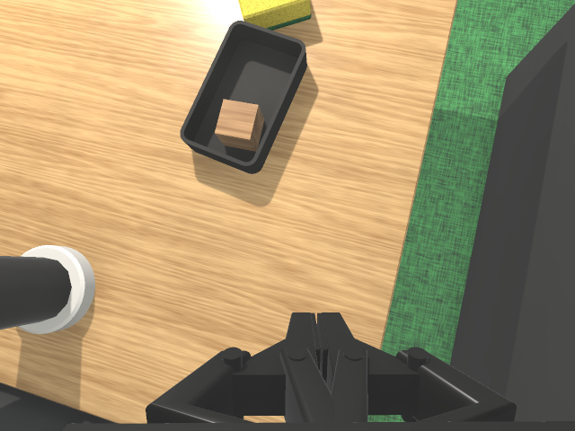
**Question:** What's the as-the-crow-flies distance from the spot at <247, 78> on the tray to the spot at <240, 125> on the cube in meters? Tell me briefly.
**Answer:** Somewhere around 0.078 m.

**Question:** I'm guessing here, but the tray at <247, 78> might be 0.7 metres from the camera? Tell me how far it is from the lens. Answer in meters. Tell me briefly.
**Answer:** The depth is 0.403 m.

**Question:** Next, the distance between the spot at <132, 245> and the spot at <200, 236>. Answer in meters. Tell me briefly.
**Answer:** approx 0.075 m

